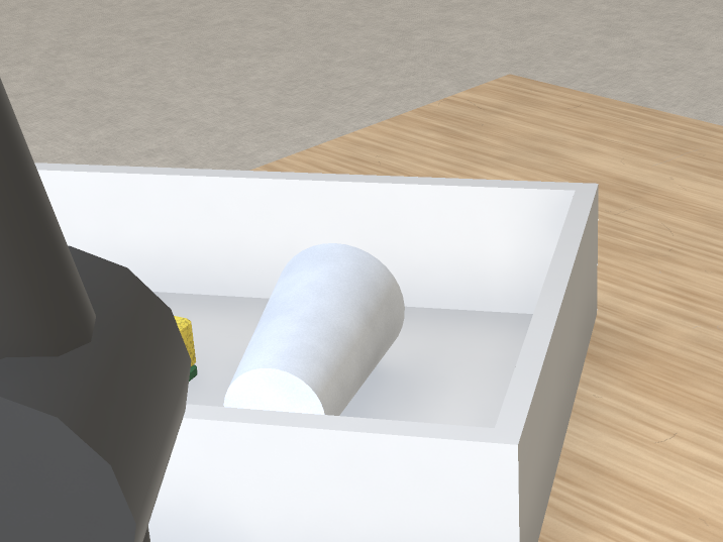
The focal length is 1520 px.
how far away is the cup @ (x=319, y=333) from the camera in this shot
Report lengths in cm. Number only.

68.4

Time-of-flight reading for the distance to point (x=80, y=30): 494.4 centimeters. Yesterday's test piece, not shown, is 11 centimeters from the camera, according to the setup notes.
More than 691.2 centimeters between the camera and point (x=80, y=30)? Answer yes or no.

No

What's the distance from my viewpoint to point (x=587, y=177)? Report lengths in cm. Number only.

103.3

